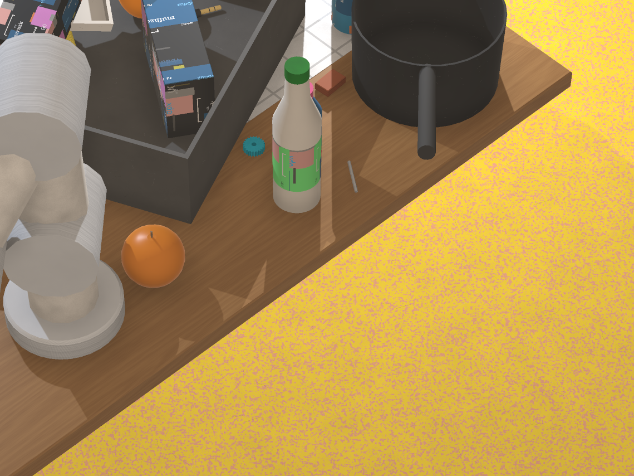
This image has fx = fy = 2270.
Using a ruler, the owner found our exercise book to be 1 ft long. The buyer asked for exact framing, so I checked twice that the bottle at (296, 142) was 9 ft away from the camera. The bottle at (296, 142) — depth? 9 ft
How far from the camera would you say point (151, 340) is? 8.9 ft
